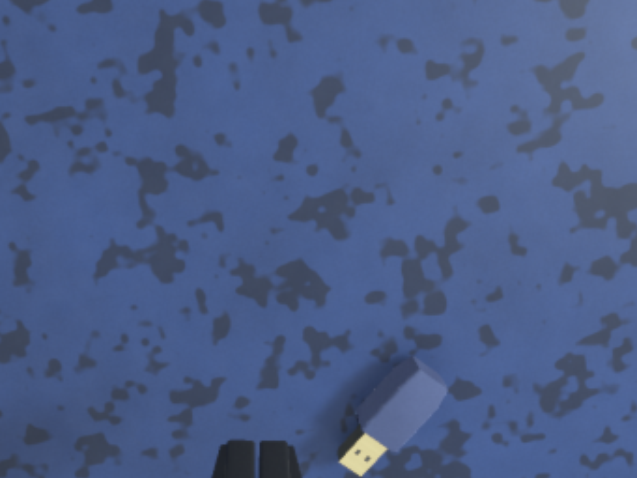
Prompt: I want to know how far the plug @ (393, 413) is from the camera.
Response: 17.1 cm

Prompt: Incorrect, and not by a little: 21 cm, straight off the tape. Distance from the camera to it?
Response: 21 cm

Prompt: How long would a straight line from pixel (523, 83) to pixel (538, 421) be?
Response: 12 cm

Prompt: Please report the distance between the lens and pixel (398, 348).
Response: 21.7 cm

